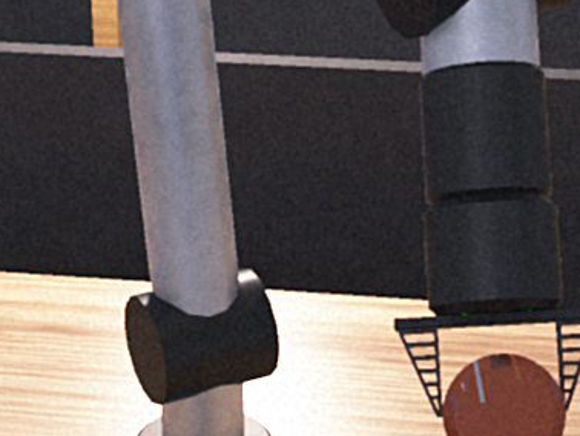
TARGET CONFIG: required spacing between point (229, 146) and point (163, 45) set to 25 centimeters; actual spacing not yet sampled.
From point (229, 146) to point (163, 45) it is 55 centimeters.
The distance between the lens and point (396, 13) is 114 centimeters.
